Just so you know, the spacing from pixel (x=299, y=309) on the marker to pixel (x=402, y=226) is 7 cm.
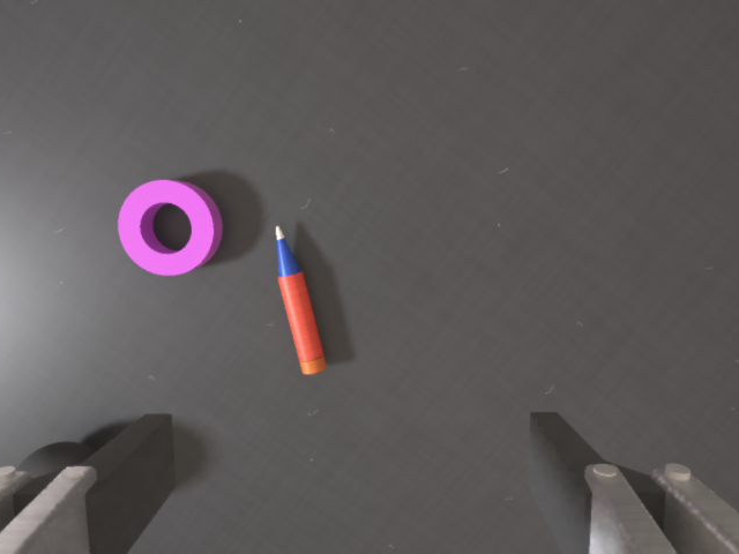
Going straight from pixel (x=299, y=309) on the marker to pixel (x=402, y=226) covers 7 cm.
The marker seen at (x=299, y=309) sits 29 cm from the camera.
